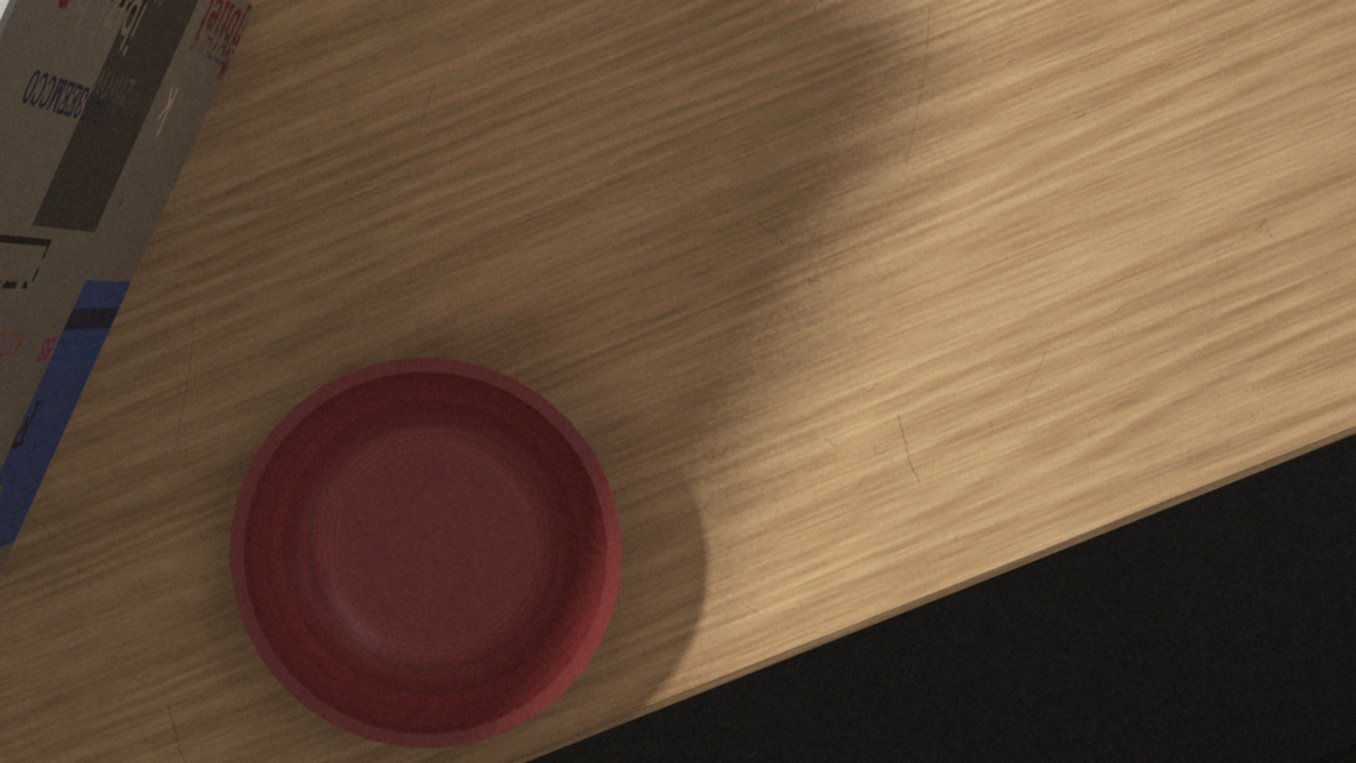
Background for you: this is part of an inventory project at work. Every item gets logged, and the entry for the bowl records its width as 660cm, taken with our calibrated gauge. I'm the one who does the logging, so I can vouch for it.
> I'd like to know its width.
About 8.3cm, going by the photo. Is 660cm a typo?
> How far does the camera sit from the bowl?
50.5cm
